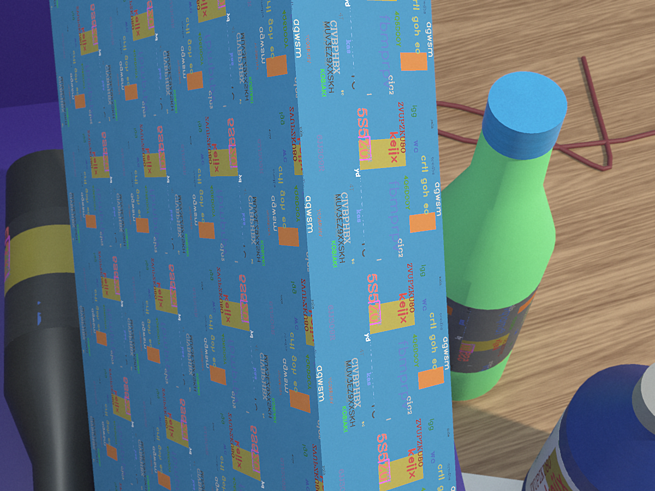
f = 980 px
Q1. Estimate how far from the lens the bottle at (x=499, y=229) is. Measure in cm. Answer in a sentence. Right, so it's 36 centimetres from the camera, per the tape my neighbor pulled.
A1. That's 36 centimetres.

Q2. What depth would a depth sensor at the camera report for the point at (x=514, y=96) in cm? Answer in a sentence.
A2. The camera is 32.3 centimetres from the point at (x=514, y=96).

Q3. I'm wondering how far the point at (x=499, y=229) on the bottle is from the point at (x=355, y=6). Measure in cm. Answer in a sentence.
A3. It comes to 12.3 centimetres.

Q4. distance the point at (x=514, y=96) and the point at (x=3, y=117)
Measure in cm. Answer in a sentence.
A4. It comes to 34.4 centimetres.

